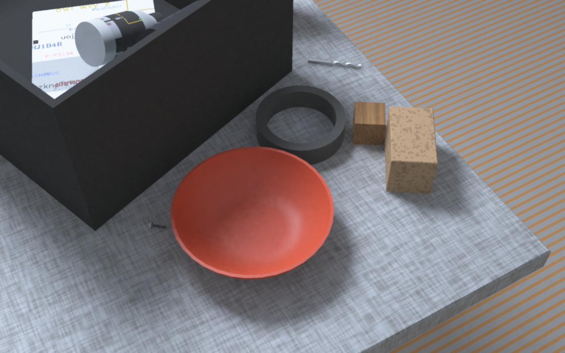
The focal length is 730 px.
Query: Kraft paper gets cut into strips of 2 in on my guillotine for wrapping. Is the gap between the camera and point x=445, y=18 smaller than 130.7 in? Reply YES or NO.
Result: YES
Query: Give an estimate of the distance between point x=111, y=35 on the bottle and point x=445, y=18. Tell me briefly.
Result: About 52.1 in apart.
